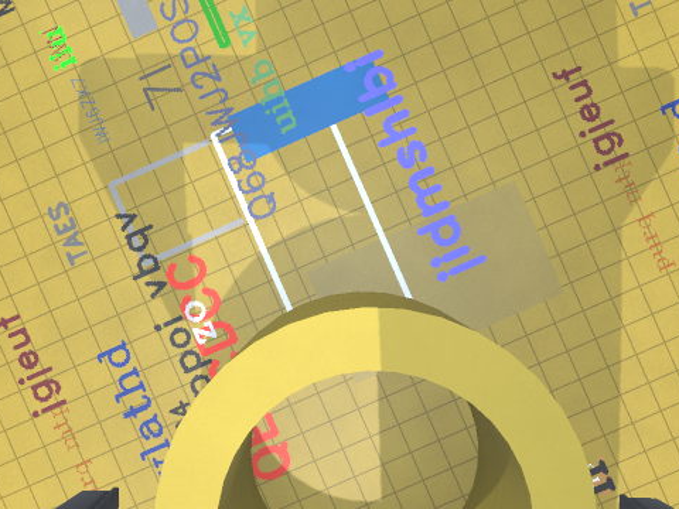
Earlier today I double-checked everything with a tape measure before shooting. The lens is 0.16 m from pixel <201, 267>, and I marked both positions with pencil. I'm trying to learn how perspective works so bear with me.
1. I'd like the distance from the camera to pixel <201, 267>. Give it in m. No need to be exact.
0.16 m
